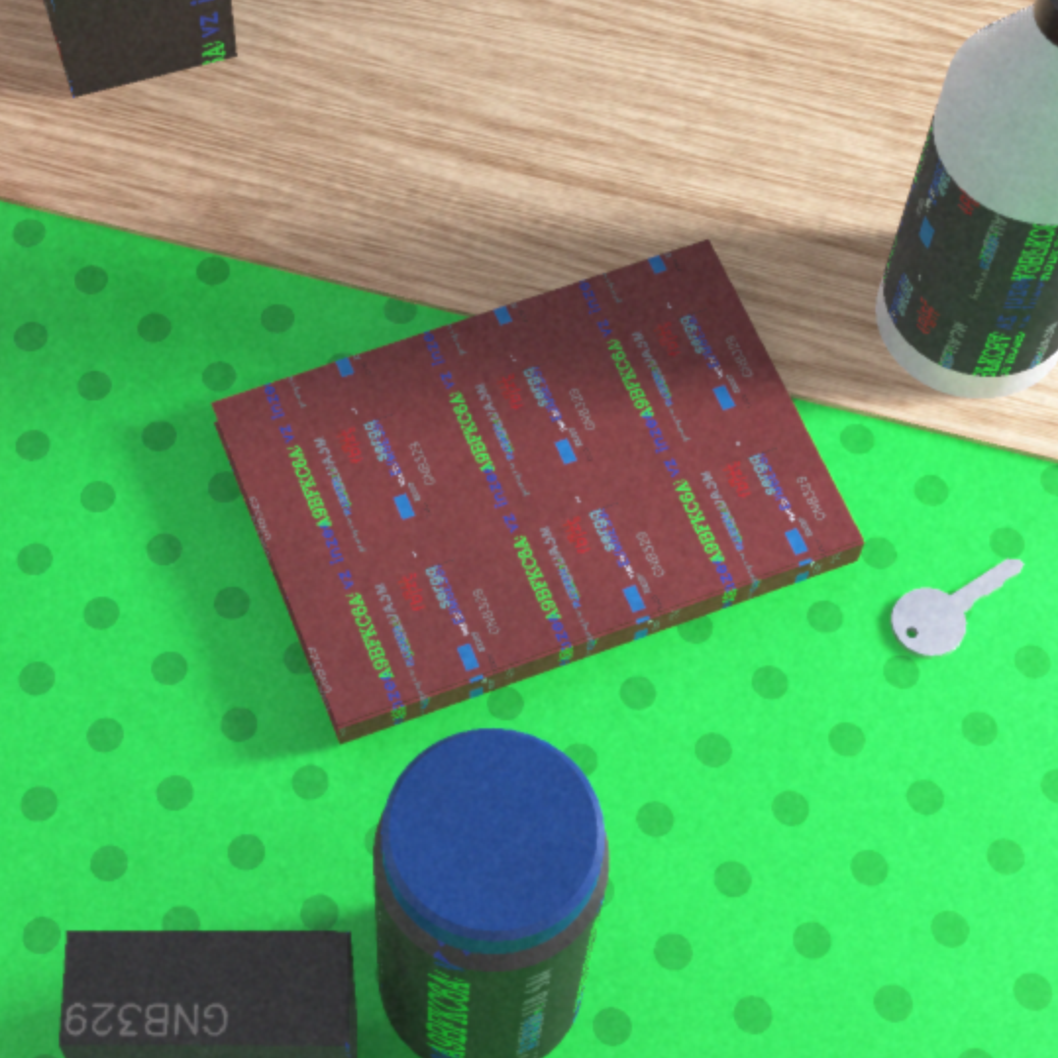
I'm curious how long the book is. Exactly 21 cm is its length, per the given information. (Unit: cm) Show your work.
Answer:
Actual size = 21.0 cm (given)
Answer: 21.0 cm
